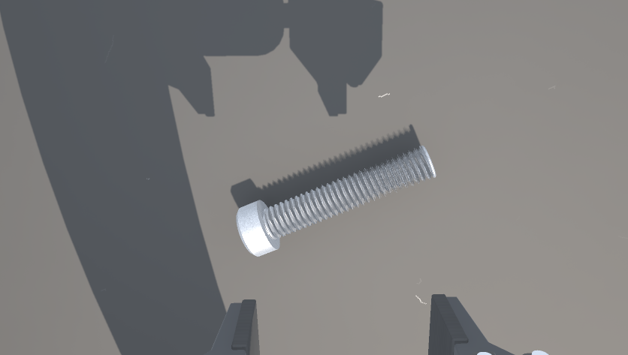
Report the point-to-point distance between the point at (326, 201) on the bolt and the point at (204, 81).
A straight line from the point at (326, 201) on the bolt to the point at (204, 81) would be 3.8 in long.
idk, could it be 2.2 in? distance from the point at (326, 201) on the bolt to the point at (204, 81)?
Straight-line distance, the point at (326, 201) on the bolt to the point at (204, 81): 3.8 in.
